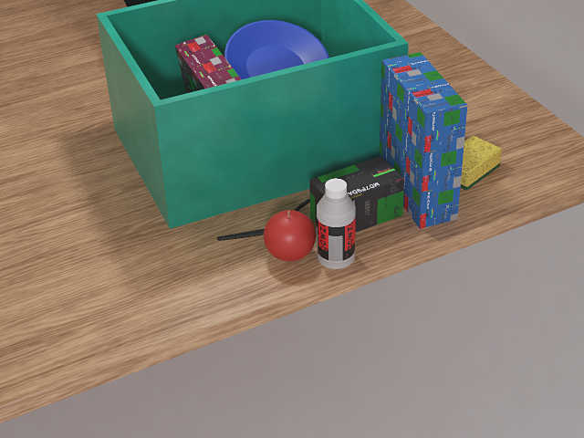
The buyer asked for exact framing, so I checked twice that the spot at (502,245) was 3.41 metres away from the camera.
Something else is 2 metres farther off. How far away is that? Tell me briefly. That would be 5.41 metres.
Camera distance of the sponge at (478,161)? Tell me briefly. 2.25 metres from the camera.
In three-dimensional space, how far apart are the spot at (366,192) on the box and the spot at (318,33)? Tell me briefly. I get 0.57 metres.
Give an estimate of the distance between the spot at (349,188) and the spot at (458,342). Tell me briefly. Straight line: 1.12 metres.
